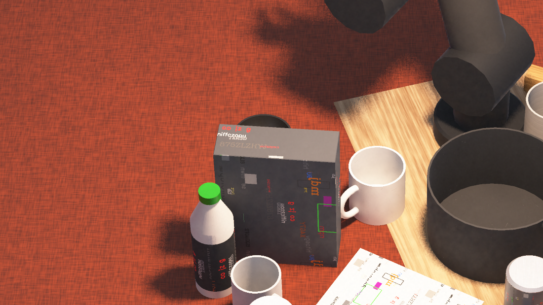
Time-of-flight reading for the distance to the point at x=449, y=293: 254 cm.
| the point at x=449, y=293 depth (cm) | 254 |
